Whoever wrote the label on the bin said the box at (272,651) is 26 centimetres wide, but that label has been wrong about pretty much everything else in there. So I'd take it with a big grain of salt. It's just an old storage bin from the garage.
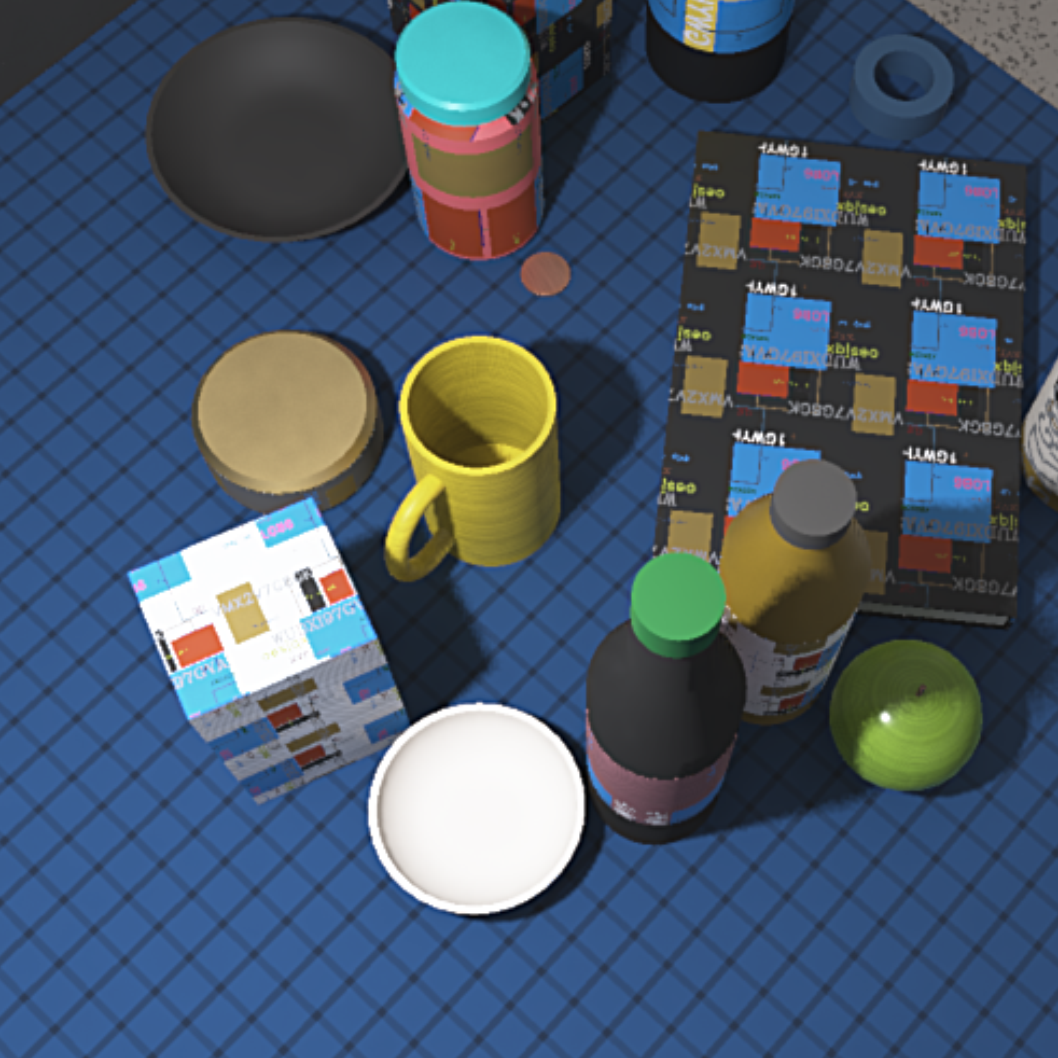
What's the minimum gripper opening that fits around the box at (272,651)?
7 centimetres
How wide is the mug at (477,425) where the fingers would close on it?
6 centimetres
